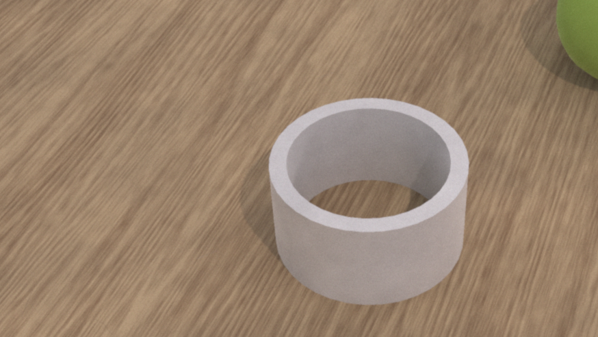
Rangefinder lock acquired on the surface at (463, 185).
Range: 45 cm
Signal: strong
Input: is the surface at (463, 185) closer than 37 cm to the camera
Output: nope
